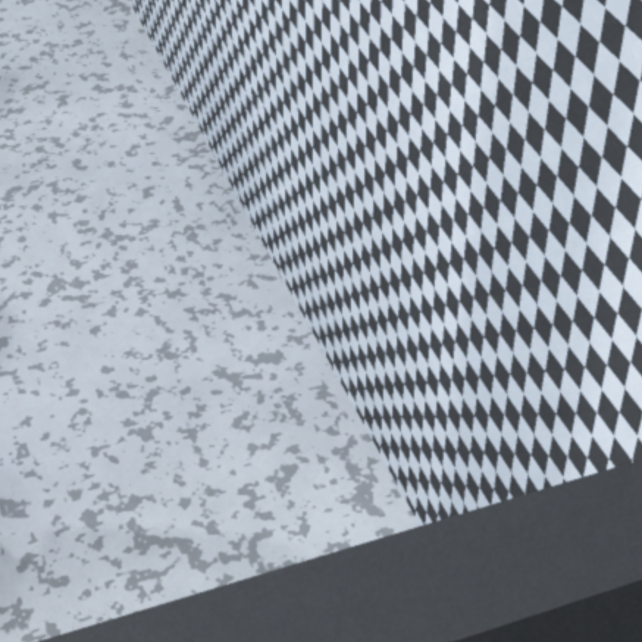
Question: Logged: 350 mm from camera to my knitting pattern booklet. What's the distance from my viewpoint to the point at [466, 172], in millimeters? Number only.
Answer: 393

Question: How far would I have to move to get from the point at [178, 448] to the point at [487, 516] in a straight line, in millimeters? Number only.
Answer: 359

